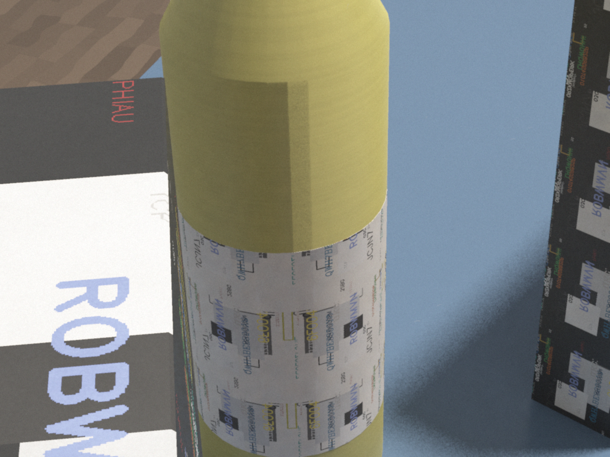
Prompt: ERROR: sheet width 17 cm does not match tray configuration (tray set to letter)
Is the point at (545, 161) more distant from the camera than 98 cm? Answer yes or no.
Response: No

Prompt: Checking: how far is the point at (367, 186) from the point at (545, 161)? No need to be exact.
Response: 34 cm

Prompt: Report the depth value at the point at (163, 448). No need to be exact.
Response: 24 cm

